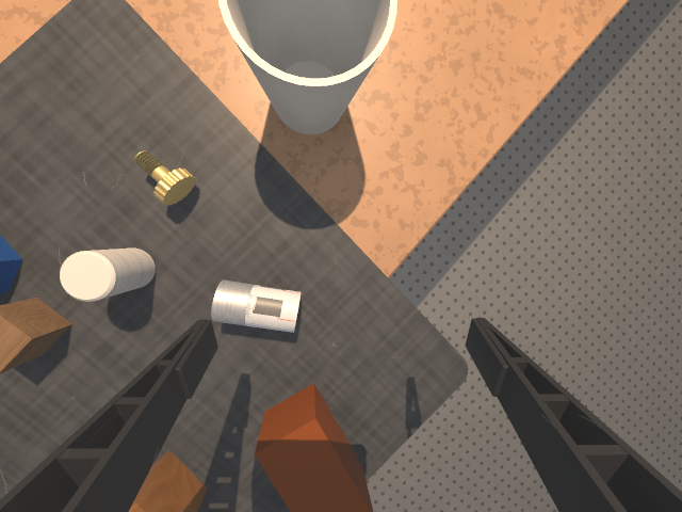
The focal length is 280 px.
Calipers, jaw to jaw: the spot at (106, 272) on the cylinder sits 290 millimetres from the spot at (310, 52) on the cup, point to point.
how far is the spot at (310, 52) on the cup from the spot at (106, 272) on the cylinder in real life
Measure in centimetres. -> 29
